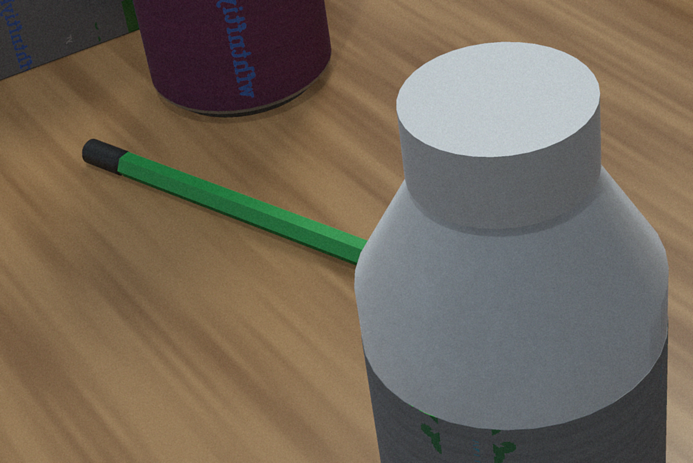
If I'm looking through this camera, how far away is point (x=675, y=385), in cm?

~32.3 cm

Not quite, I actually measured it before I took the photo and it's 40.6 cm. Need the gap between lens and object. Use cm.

40.6 cm

